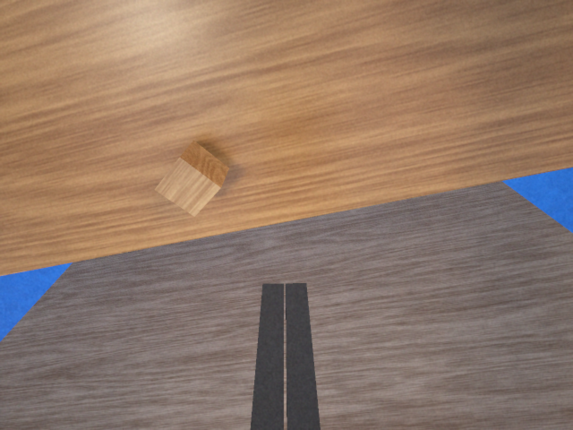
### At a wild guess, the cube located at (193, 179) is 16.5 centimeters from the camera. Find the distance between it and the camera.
It's about 14.3 centimeters away.

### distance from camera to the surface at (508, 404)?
Somewhere near 30.8 centimeters.

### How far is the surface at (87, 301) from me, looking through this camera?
The depth is 61.9 centimeters.

